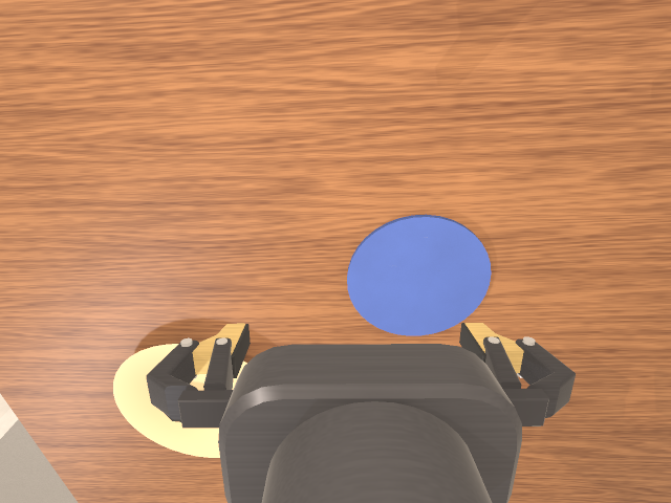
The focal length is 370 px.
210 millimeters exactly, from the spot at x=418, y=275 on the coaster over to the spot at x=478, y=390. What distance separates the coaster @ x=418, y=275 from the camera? 328 millimeters.
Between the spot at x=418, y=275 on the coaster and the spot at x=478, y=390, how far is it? 210 millimeters.
